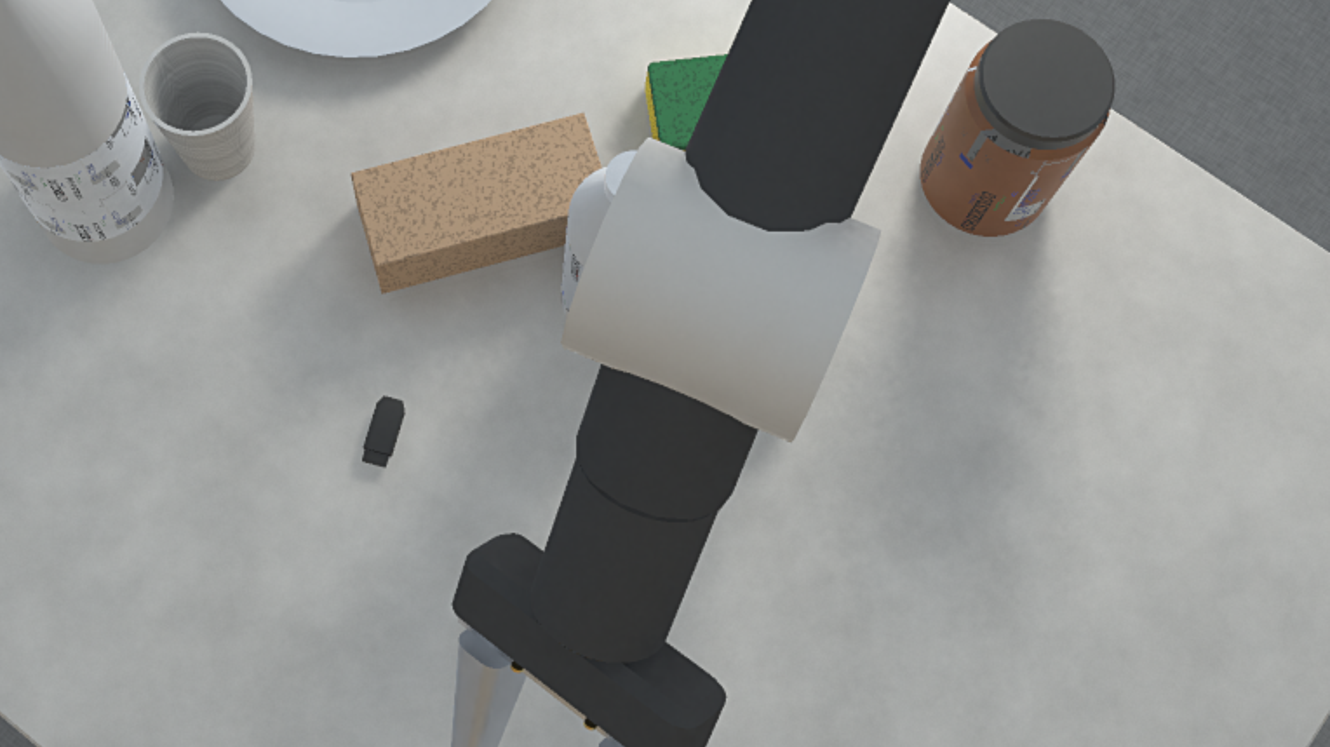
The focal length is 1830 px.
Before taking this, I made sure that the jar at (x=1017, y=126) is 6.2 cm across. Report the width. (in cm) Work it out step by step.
Physical span = 6.2 cm (given)
No estimate is needed, so the answer is 6.2 cm.
